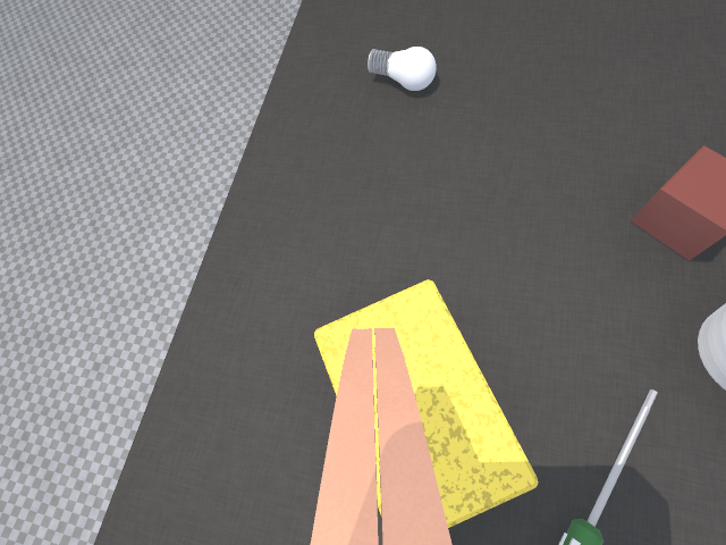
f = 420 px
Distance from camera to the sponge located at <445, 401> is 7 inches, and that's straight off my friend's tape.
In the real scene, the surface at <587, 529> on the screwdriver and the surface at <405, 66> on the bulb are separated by 10 inches, point to point.
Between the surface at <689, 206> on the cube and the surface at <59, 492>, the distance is 53 inches.
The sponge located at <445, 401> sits 7 inches from the camera.
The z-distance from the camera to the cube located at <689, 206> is 8 inches.
